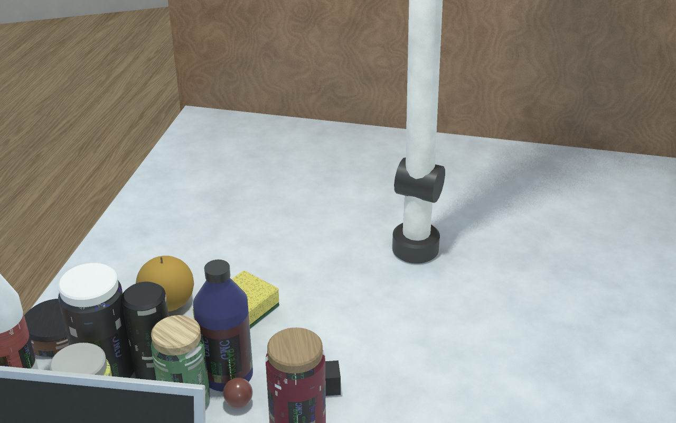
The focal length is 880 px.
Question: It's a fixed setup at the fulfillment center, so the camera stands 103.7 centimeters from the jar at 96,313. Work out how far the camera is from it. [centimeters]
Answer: 103.7 centimeters

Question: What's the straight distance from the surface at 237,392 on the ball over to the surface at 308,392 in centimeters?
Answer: 12.3 centimeters

